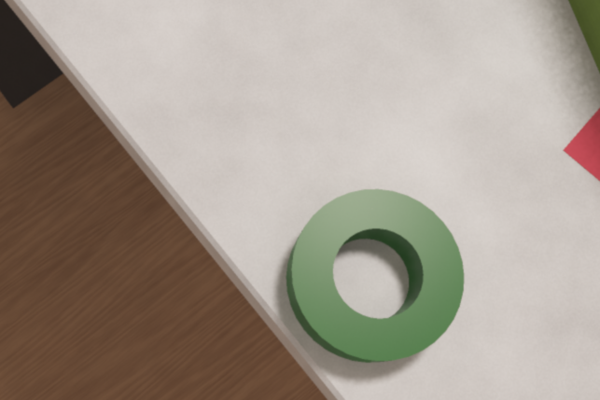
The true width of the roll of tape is 63 mm.
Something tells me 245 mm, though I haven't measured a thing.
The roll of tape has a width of 63 mm.
